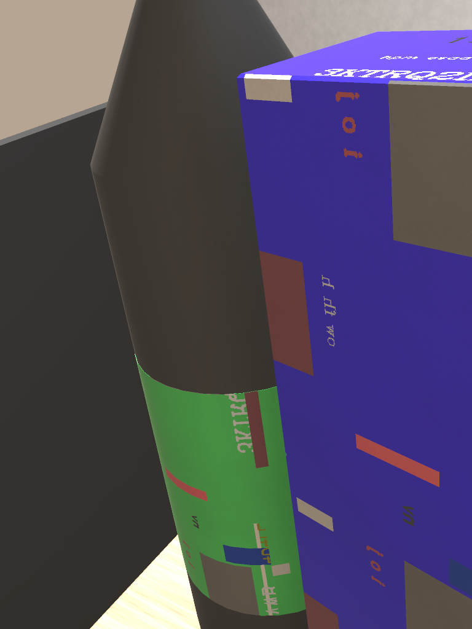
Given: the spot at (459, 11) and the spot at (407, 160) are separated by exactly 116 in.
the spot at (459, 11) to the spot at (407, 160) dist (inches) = 116
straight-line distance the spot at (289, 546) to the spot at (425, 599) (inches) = 2.5
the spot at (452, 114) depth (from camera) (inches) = 3.8
